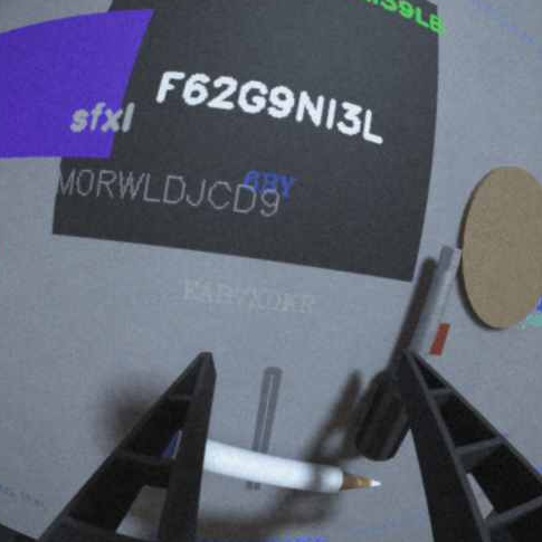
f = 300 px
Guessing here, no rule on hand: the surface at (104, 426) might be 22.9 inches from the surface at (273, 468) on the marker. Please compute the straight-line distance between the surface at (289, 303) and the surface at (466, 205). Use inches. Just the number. 3.6
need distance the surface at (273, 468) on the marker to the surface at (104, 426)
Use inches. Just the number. 3.1
